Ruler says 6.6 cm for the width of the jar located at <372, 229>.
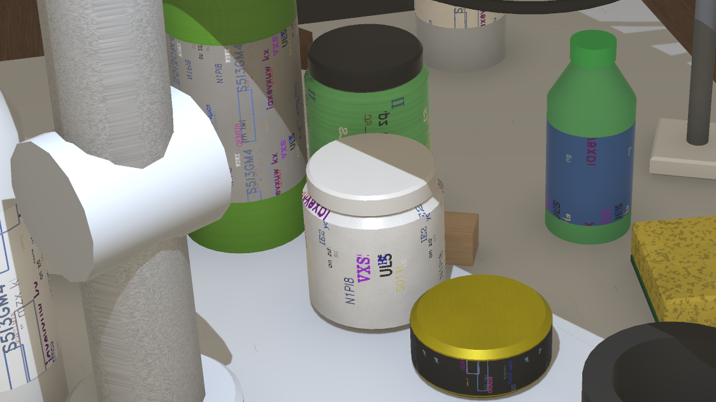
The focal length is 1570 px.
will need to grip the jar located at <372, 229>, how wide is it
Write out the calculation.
True span: about 6.6 cm (as stated)
There's nothing to calculate: the width is 6.6 cm.
